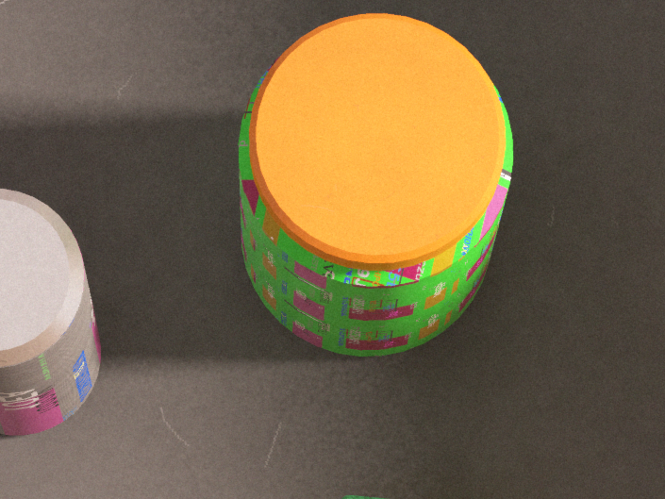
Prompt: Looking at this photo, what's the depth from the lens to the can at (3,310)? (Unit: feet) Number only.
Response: 4

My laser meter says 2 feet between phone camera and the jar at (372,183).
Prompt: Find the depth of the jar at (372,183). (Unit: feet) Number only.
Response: 2

